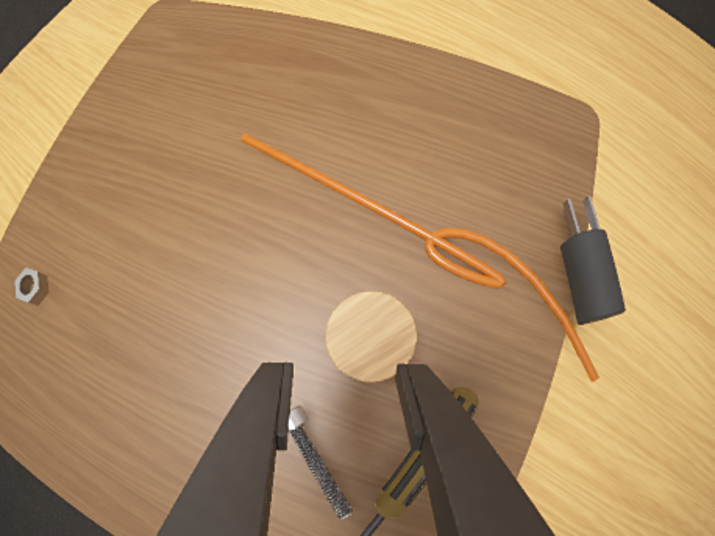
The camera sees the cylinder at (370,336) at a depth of 18 cm.
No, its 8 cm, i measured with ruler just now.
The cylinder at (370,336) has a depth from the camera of 8 cm.
